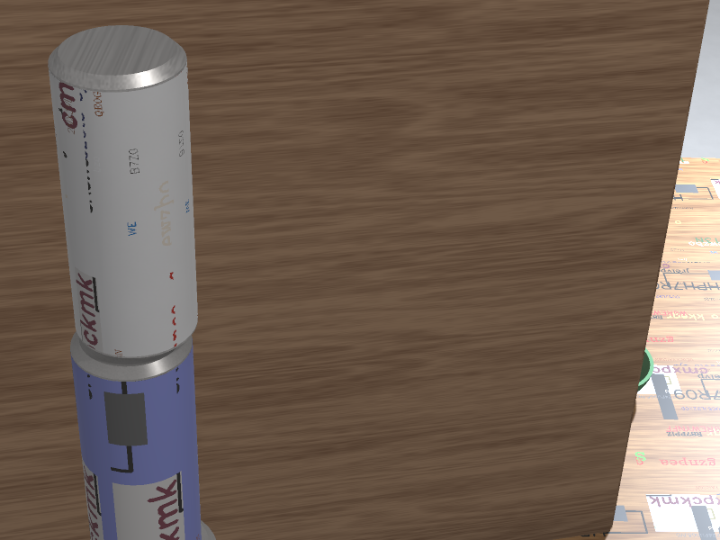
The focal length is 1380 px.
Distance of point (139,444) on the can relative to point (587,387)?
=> 37.4 cm
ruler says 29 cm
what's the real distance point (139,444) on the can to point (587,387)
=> 29 cm
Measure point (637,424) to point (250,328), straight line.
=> 30.6 cm
